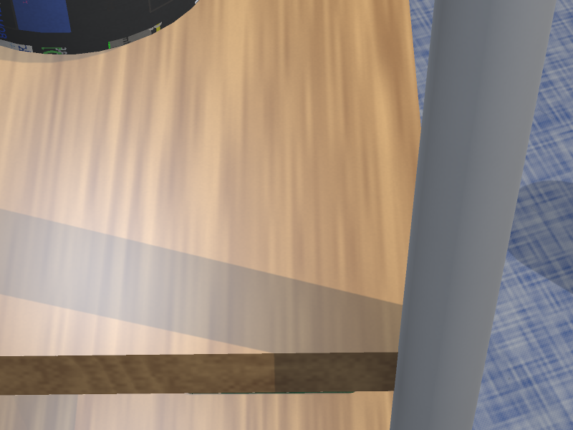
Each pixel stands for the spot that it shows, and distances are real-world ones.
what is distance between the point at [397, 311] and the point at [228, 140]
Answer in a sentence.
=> The direct distance between the point at [397, 311] and the point at [228, 140] works out to 6.9 centimetres.
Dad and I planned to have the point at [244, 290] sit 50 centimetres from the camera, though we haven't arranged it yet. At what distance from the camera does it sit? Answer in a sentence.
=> The distance from the camera to the point at [244, 290] is 33.4 centimetres.
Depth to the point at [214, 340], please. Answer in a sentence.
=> The distance from the camera to the point at [214, 340] is 32.5 centimetres.
